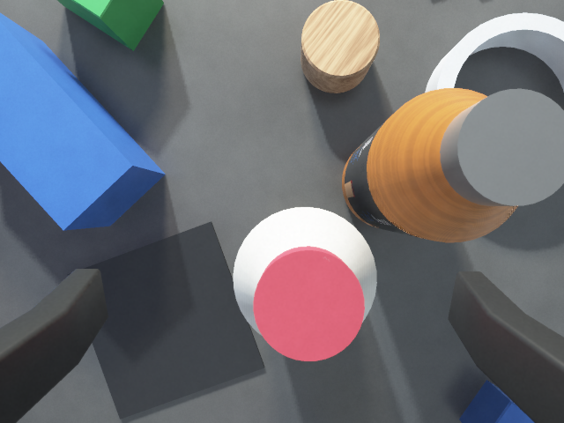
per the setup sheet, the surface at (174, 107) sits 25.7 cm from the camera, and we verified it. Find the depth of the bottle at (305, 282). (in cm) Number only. 11.3
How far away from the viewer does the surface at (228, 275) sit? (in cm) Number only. 25.4
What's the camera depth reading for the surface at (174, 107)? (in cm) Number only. 25.7
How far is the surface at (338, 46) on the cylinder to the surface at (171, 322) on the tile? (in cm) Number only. 18.6
